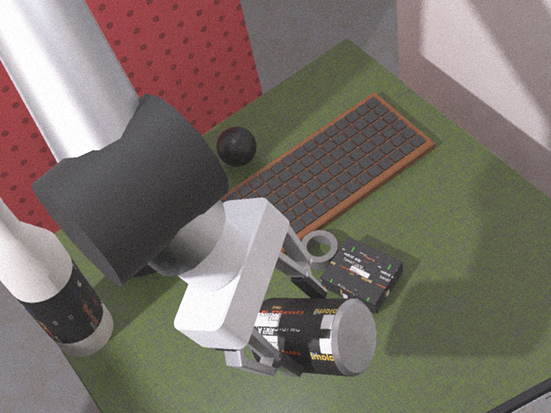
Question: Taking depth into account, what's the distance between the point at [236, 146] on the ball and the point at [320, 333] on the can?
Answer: 42.5 cm.

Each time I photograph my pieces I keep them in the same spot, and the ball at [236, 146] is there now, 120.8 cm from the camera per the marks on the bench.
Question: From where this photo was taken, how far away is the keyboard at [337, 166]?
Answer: 120.5 cm.

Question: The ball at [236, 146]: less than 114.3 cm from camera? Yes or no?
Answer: No.

